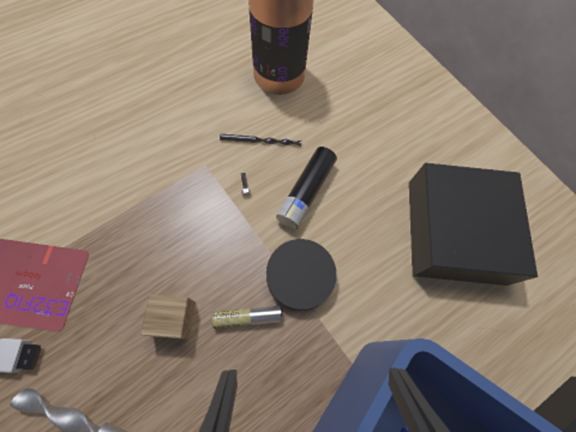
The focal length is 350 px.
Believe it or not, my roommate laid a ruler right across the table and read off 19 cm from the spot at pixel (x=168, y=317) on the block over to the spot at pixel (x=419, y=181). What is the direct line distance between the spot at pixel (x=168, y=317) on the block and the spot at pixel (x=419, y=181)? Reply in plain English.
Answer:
The stated value is 19 cm.
